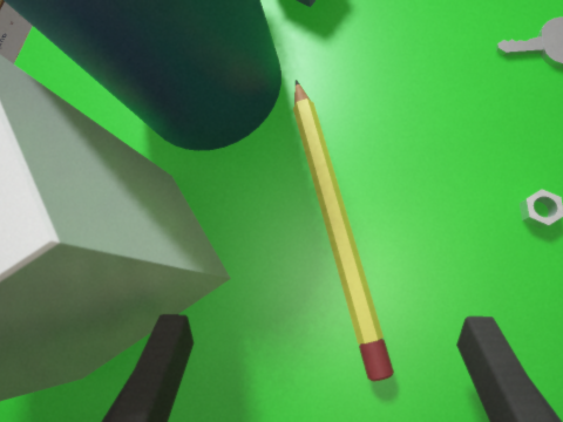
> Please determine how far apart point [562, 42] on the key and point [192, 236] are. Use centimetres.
18
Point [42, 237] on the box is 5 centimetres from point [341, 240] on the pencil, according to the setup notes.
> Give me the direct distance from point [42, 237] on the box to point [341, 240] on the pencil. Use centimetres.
5
